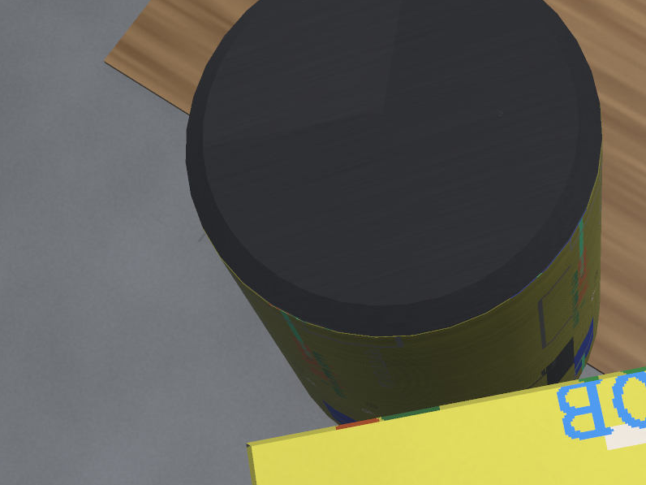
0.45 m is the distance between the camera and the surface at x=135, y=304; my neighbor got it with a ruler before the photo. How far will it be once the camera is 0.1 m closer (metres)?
0.35

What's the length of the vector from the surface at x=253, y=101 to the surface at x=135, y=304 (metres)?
0.135

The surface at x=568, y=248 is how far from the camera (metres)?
0.318

